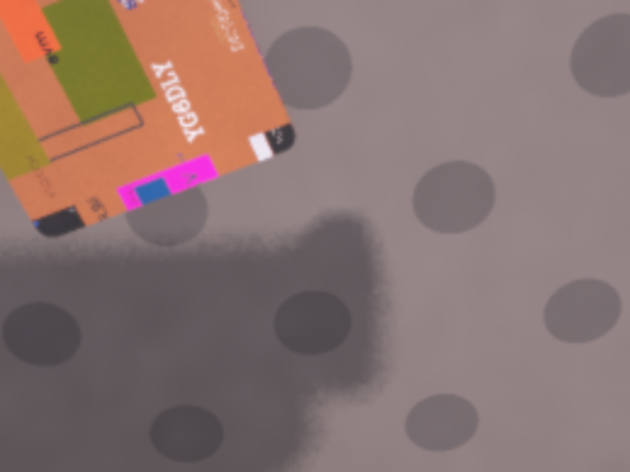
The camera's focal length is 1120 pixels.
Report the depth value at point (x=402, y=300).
About 23 cm.
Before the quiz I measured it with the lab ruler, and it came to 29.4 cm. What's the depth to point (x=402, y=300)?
29.4 cm.
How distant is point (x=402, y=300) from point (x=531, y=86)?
About 6.6 cm.
